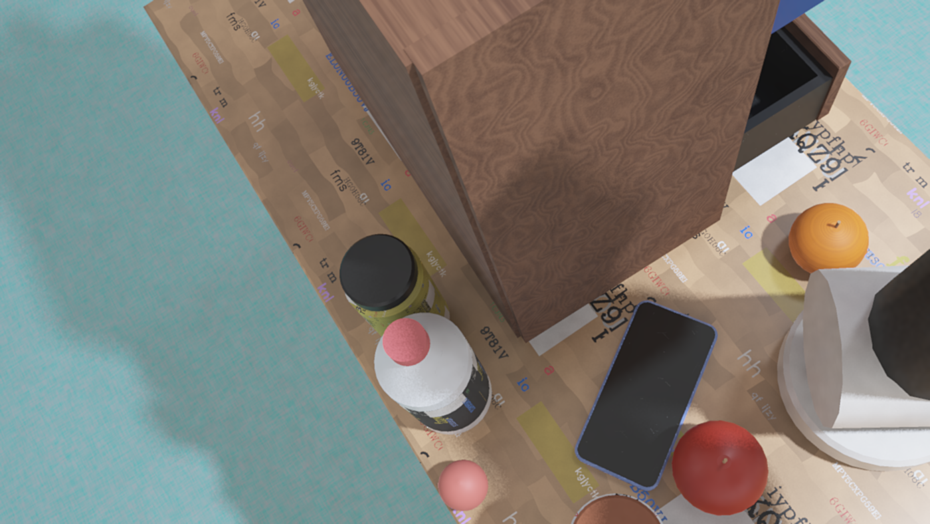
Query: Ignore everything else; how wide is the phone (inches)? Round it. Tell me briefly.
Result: 3 inches or so.
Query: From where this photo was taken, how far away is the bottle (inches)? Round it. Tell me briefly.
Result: 24 inches or so.
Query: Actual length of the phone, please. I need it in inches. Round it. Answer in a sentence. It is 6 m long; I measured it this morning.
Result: I think there's been a mix-up: it looks like 6 inches, not 6 m.
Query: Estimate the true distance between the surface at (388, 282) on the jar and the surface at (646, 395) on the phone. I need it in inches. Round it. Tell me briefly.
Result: roughly 9 inches
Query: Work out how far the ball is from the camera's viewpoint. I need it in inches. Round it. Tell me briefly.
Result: Roughly 27 inches.
